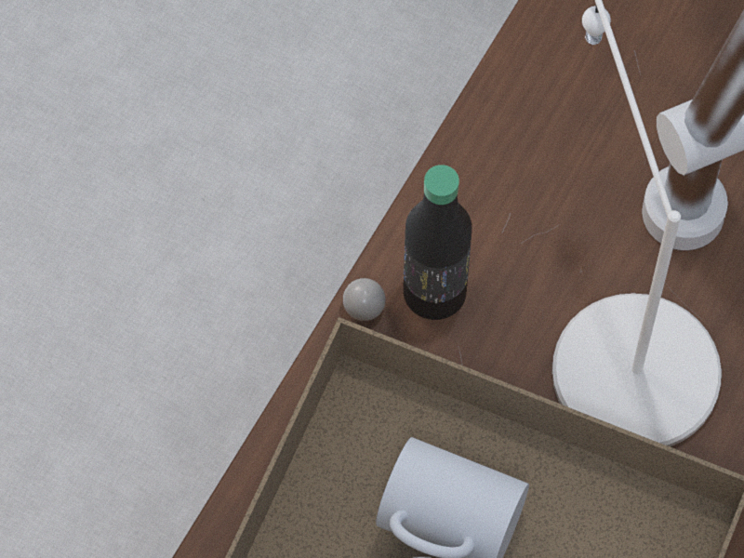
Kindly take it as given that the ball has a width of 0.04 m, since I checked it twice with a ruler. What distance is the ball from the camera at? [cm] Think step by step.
Physical size ~ 4.0 cm (from the question)
Edge pixels: (349, 284), (379, 314)
Size in the image = sqrt((379 - 349)**2 + (314 - 284)**2) = 42 px
Focal length ~ 2670 px
Distance from the camera = focal length * physical size / size in the image = 2670 * 4.0 / 42 = 254.3 cm
